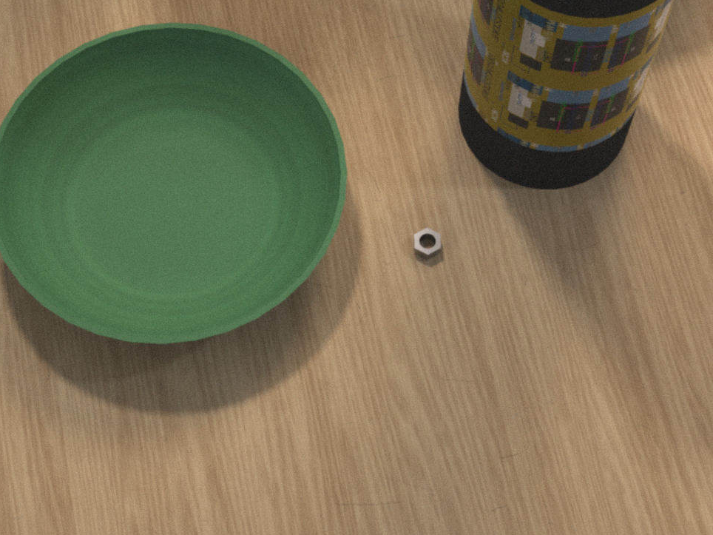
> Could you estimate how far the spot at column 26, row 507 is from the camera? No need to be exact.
70 centimetres
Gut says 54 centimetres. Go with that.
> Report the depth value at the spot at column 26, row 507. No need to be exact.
70 centimetres
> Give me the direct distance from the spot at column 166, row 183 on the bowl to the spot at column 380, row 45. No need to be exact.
14 centimetres
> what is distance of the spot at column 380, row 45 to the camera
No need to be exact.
80 centimetres
